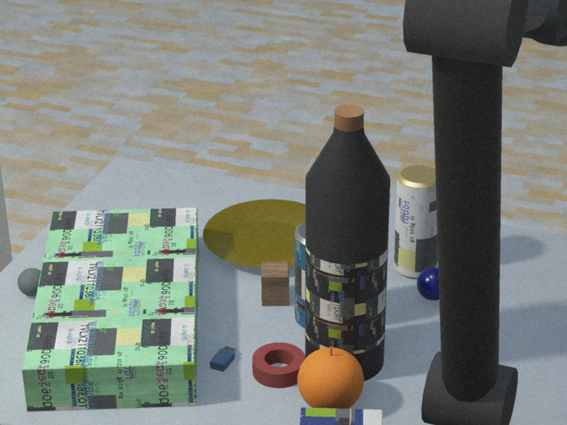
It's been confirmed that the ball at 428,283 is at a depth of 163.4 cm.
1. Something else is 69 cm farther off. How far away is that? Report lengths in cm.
232.4 cm.
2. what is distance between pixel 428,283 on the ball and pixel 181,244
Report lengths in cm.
29.8 cm.
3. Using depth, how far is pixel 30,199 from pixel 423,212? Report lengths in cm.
191.7 cm.
